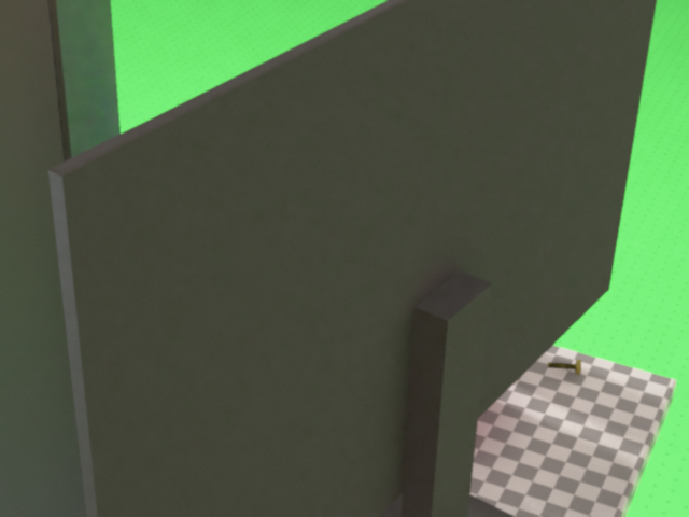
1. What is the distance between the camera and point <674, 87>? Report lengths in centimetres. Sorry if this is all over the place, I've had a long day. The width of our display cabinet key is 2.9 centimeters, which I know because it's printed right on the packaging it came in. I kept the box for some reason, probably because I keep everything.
Around 347.5 centimeters
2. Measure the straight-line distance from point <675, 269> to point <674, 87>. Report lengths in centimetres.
Around 93.4 centimeters
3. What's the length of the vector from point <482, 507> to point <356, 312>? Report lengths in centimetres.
Around 35.6 centimeters
